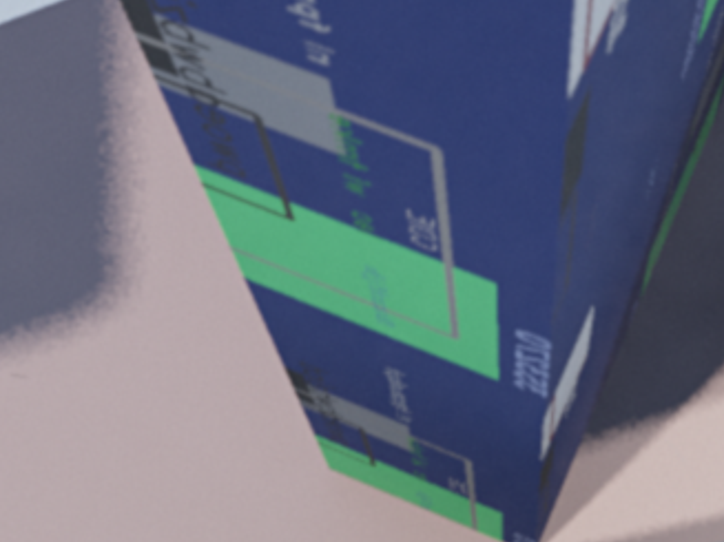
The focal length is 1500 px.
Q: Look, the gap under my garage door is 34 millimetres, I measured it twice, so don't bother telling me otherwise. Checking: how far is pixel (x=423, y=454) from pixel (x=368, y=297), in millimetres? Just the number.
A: 92
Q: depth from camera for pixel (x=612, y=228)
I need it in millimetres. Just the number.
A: 249
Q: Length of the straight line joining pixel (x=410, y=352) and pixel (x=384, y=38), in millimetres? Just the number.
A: 110
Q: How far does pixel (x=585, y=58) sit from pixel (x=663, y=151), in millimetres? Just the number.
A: 140
